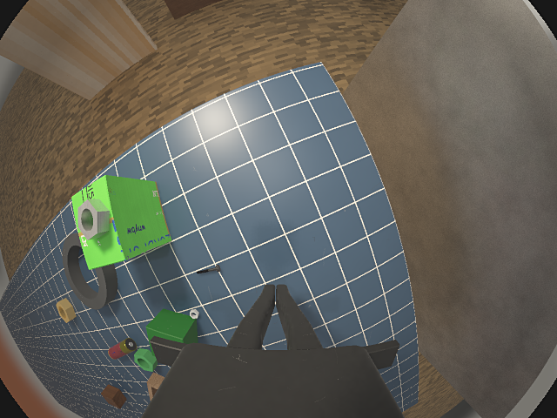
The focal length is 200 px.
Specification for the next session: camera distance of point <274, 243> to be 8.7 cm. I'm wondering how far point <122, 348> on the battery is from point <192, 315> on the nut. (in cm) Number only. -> 14.8
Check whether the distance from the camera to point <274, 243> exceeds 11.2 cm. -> Yep.
